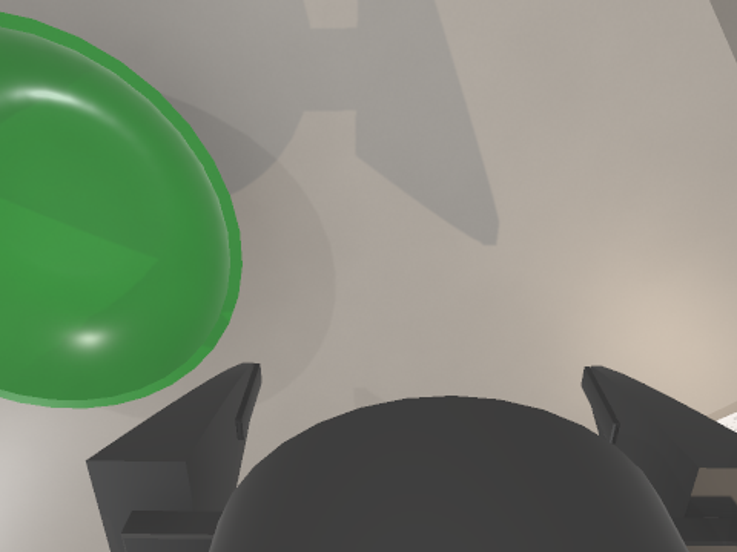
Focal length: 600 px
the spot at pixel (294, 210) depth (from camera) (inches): 7
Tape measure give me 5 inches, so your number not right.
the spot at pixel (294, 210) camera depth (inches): 5
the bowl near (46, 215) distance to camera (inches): 5
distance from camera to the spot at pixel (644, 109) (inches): 5
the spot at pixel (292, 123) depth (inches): 5
